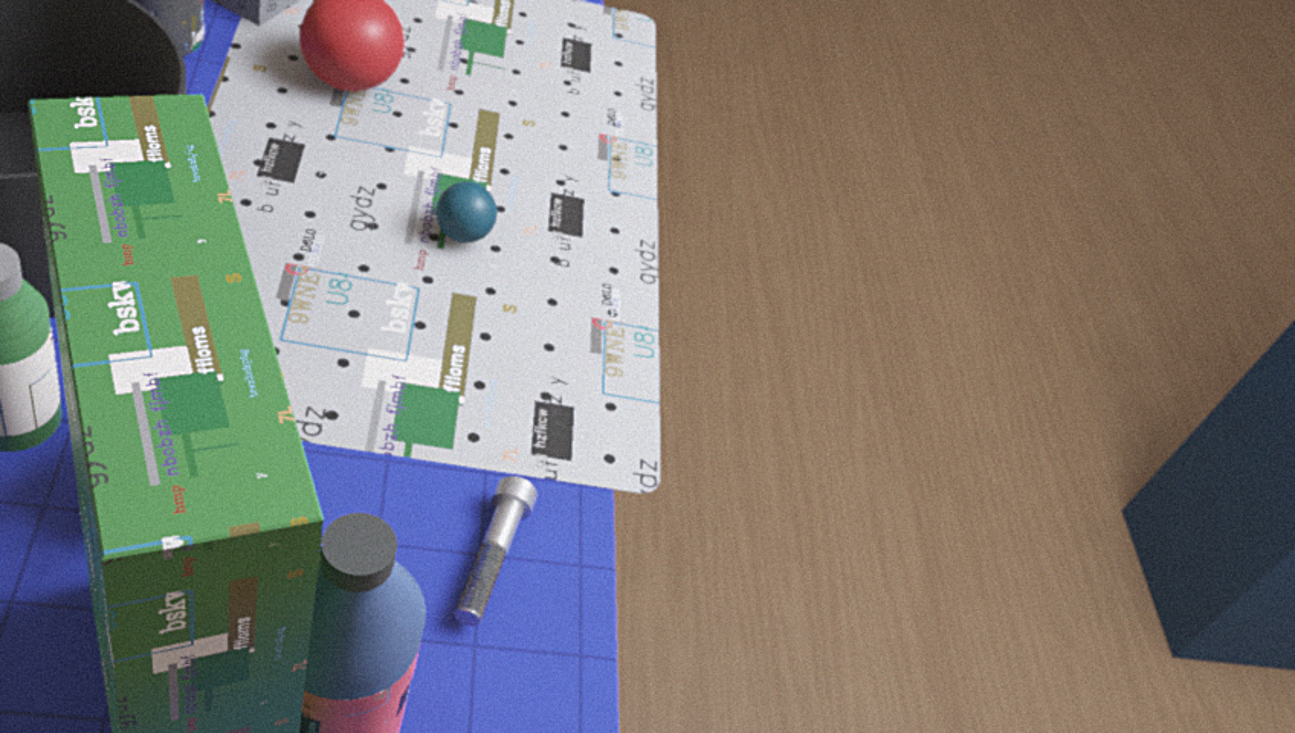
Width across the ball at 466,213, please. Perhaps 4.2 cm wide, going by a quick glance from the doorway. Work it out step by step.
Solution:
Distance from the camera ≈ 86.9 cm
Edges: (435, 212), (497, 212)
Size in the image = 497 − 435 = 62 px
Focal length ≈ 1260 px
Physical size = distance from the camera × size in the image / focal length = 86.9 × 62 / 1260 = 4.3 cm
